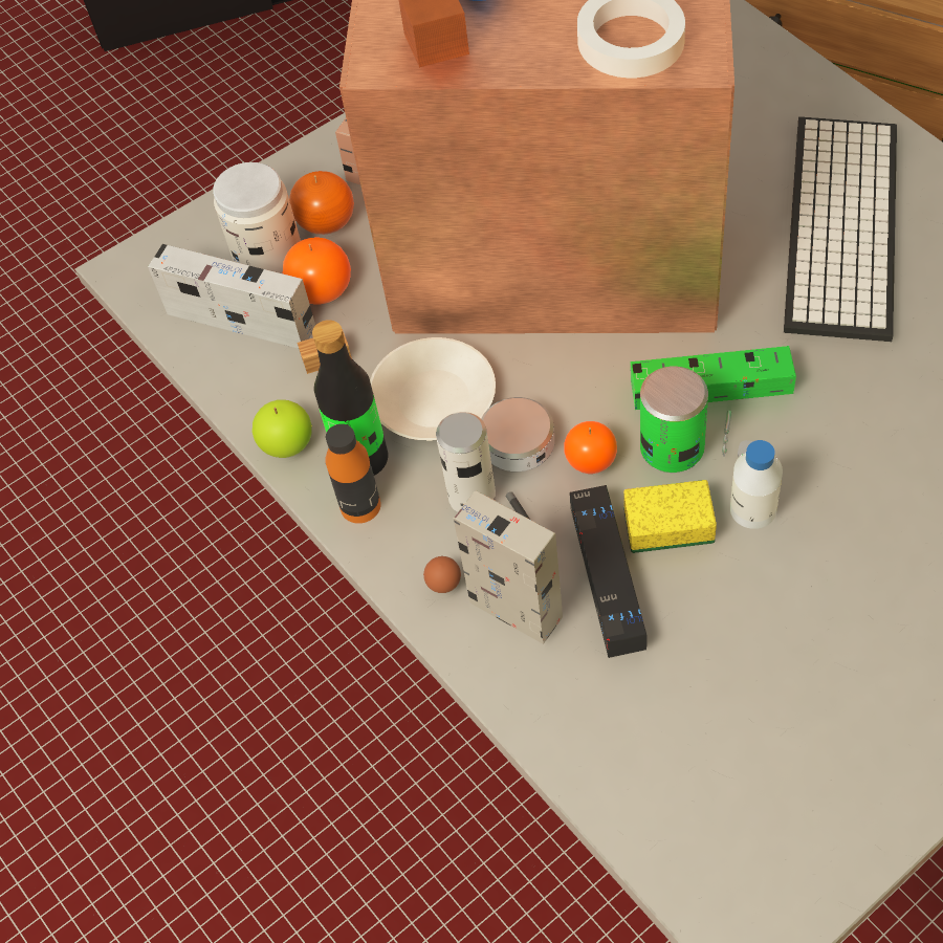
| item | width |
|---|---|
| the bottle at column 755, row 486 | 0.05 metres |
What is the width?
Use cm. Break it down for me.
True size ≈ 5.0 cm (your figure)
So the width is 5.0 cm.
